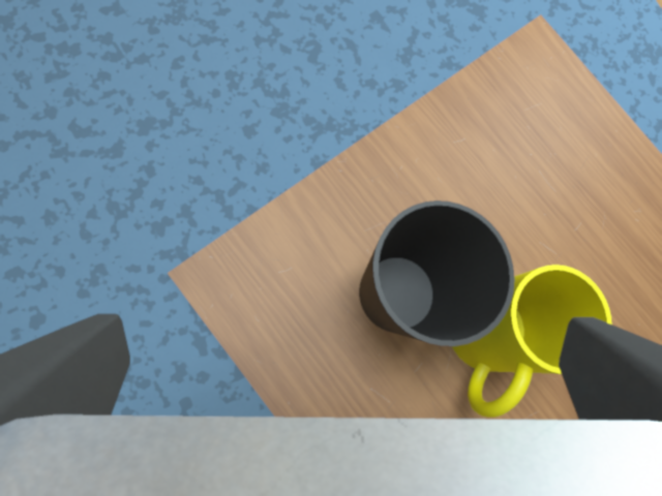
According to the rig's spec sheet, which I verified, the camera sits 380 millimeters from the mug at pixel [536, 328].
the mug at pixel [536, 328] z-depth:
380 millimeters
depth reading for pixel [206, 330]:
364 millimeters
